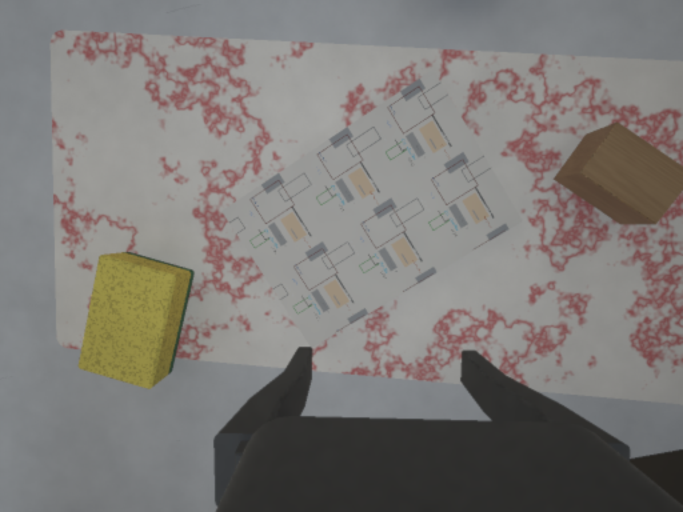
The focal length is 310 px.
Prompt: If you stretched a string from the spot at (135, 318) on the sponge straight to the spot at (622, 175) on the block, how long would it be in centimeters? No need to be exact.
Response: 42 cm.

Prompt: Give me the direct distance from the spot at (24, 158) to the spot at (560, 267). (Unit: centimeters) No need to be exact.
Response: 52 cm.

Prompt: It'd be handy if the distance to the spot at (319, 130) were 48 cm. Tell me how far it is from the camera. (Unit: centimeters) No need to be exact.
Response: 28 cm.

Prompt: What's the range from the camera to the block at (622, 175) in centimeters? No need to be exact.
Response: 24 cm.

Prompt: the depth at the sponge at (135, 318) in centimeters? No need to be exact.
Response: 27 cm.

